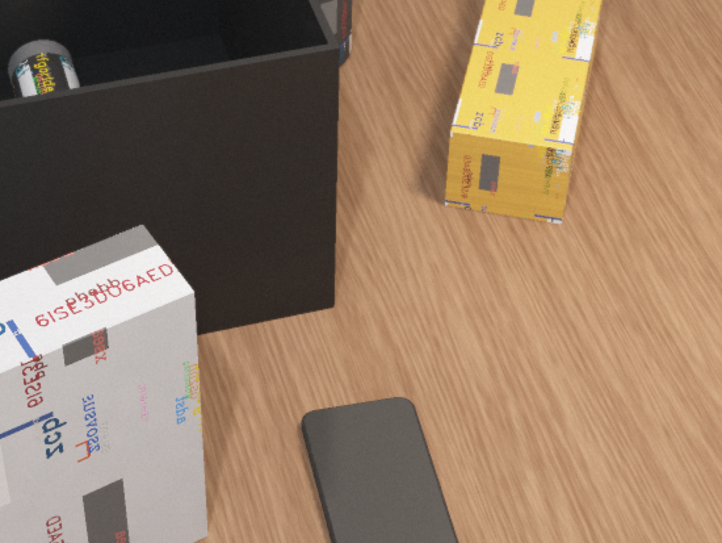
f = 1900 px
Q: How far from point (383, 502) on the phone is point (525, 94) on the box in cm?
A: approximately 32.6 centimetres
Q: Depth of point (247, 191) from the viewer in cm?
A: approximately 115.9 centimetres
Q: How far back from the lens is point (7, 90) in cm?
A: approximately 139.8 centimetres
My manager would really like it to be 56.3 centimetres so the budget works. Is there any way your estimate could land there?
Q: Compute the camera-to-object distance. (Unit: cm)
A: approximately 139.8 centimetres
